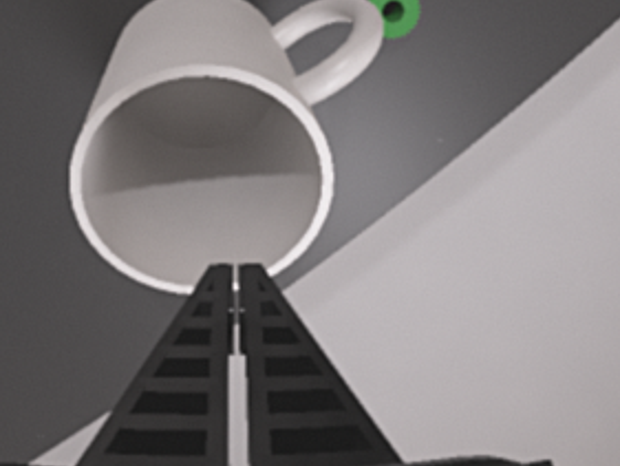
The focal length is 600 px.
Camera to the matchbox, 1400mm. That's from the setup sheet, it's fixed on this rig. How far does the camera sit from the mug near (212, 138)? 273mm
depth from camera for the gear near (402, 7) 247mm
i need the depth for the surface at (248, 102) 266mm
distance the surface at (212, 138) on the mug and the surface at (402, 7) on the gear 105mm
